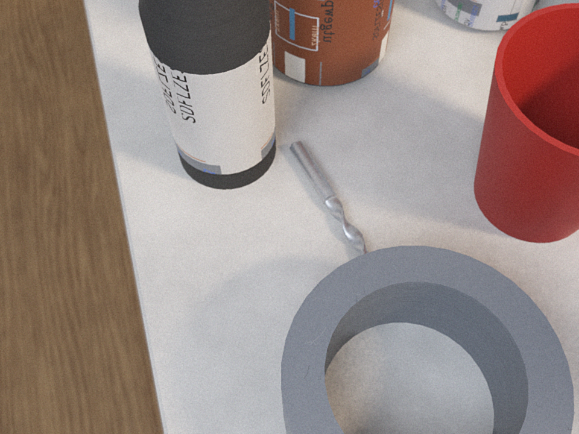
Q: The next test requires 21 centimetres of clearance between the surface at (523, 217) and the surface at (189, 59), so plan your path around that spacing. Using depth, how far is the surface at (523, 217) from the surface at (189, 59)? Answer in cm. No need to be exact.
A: From the surface at (523, 217) to the surface at (189, 59) it is 17 centimetres.
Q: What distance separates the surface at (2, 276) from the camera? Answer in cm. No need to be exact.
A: The surface at (2, 276) has a depth from the camera of 123 centimetres.
